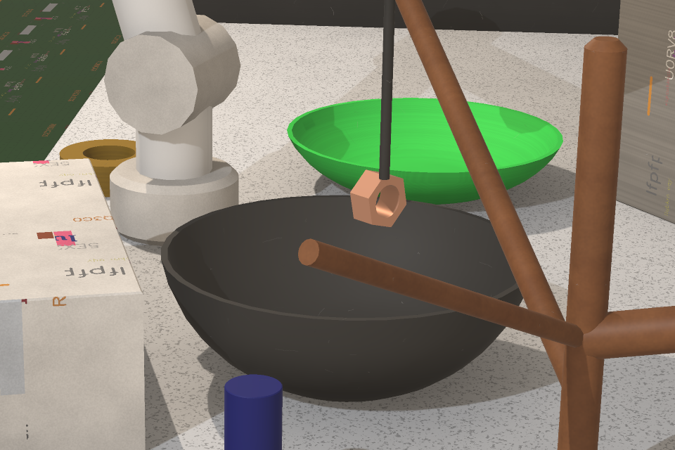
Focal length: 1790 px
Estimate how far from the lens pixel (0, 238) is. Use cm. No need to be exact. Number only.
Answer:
78
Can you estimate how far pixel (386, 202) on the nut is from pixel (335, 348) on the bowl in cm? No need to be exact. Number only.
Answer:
18
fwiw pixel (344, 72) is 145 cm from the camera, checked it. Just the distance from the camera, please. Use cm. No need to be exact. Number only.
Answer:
145
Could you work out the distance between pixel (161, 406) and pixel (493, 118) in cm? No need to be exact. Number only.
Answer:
46
